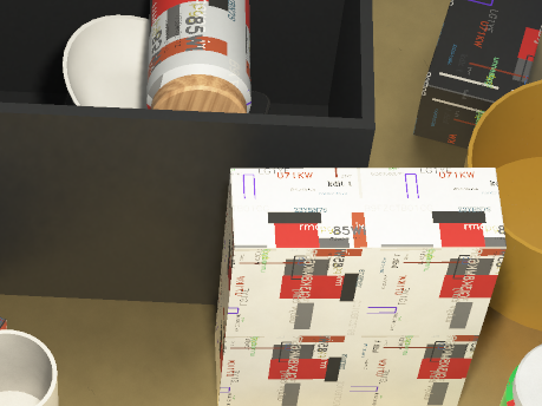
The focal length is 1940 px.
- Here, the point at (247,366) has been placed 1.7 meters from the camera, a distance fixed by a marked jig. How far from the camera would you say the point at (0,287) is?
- 1.81 meters.
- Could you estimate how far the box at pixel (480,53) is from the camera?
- 1.93 meters.
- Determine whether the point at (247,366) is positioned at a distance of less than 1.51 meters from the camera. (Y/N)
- N.
